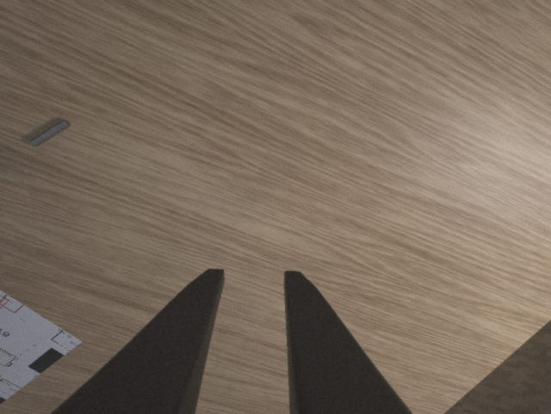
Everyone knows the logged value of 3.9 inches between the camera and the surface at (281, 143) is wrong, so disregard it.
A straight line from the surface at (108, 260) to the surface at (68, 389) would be 8.3 inches long.
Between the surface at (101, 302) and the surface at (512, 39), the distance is 16 inches.
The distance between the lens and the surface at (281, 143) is 8.4 inches.
